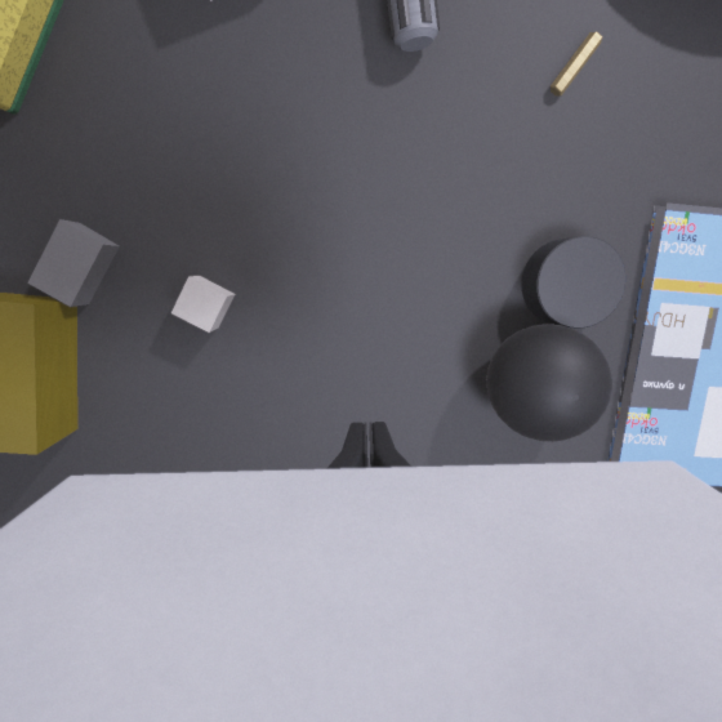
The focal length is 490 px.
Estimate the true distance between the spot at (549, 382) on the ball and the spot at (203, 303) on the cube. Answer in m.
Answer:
0.19 m
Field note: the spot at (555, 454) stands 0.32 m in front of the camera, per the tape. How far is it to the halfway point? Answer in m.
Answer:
0.16 m
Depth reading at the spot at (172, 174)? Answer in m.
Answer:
0.27 m
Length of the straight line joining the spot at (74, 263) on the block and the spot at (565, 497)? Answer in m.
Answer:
0.27 m
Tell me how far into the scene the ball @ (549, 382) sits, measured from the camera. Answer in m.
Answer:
0.24 m
